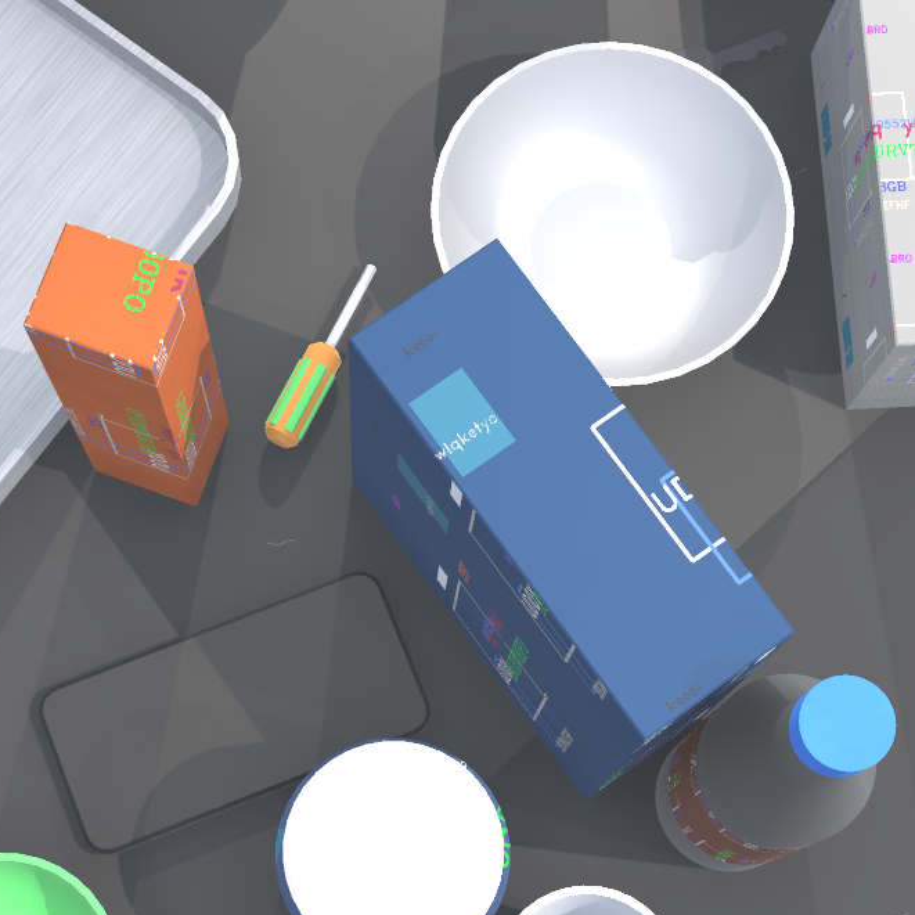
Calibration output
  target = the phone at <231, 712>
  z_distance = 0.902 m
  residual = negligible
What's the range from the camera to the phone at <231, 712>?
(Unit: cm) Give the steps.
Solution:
Distance from the camera = 90.2 cm (given)
No estimate is needed, so the answer is 90.2 cm.
